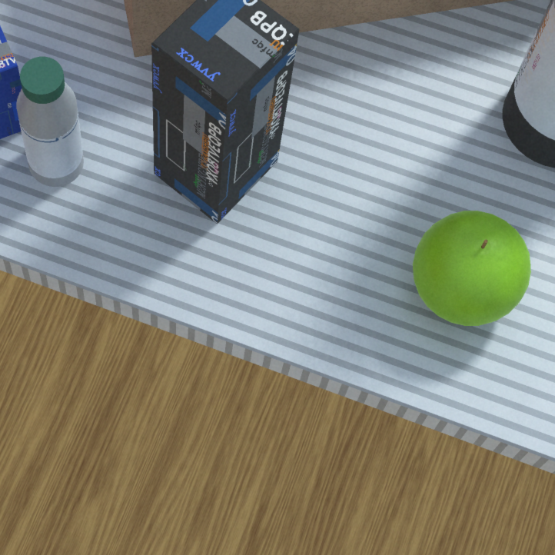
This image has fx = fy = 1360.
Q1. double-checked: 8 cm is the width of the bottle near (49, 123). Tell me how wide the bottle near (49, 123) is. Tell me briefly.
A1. According to the information above, 8 cm.

